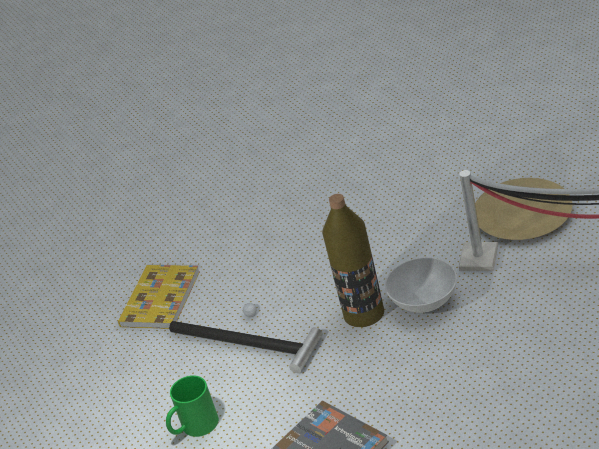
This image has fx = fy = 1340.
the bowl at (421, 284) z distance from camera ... 9.4 ft.
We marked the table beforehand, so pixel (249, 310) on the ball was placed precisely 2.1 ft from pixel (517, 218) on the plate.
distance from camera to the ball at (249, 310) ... 9.6 ft.
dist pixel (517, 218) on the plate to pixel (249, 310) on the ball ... 2.1 ft.
